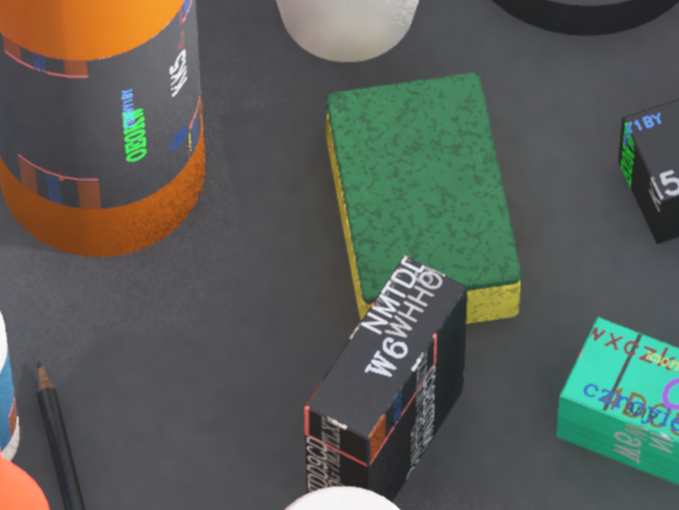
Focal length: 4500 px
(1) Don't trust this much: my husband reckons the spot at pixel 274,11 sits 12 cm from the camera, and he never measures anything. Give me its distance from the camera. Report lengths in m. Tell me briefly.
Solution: Approximately 1.96 metres.
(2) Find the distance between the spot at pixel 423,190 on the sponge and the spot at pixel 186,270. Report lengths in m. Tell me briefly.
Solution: About 0.11 metres, straight-line.
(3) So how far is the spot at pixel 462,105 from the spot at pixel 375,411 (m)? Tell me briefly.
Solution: It comes to 0.19 metres.
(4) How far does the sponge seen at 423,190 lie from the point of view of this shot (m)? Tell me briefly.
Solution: Maybe 1.87 metres.
